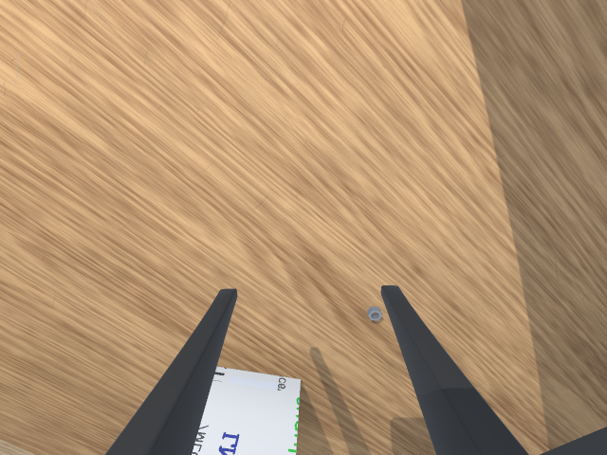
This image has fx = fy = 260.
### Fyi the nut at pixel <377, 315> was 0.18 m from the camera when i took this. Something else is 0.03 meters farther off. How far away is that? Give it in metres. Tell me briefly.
It works out to 0.21 meters.

